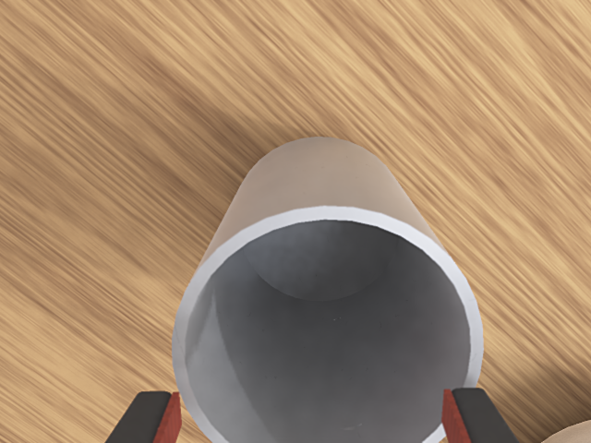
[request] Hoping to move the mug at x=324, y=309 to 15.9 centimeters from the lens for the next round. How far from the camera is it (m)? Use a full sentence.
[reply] The mug at x=324, y=309 has a depth from the camera of 0.237 m.
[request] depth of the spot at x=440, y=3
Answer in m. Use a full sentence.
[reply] The distance from the camera to the spot at x=440, y=3 is 0.214 m.
